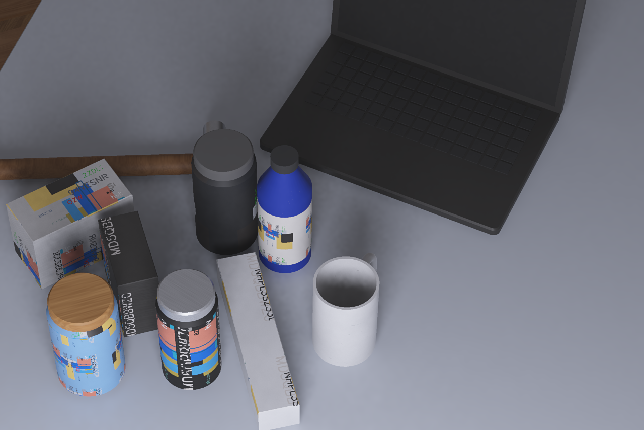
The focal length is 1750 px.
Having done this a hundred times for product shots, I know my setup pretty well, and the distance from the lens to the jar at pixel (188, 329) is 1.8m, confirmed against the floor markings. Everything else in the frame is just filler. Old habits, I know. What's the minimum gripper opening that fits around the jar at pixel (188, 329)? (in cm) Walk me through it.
Distance from the camera = 180.0 cm (from the question)
Edges: (158, 331), (219, 327)
Size in pixels = √((219 - 158)² + (331 - 327)²) = 61 px
Real size = distance from the camera × size in pixels / focal length = 180.0 × 61 / 1750 = 6.3 cm
